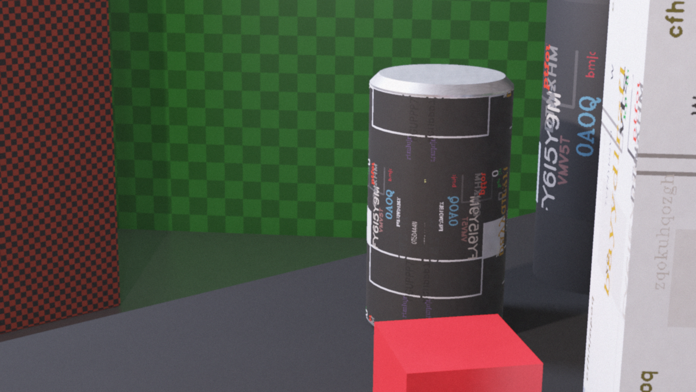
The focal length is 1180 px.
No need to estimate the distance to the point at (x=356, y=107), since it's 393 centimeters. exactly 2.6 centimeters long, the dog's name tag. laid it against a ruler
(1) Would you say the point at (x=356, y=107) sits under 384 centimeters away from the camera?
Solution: no
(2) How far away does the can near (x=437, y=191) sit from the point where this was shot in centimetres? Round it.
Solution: 55 centimeters
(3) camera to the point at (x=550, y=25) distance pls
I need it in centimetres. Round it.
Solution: 64 centimeters
